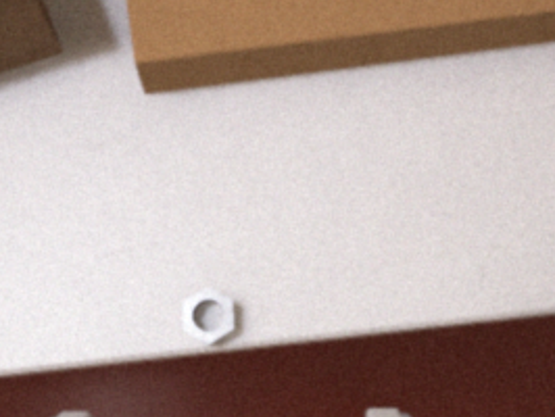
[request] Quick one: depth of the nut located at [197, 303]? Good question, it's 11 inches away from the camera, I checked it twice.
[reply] 11 inches
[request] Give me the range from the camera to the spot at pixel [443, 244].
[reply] Approximately 12.2 inches
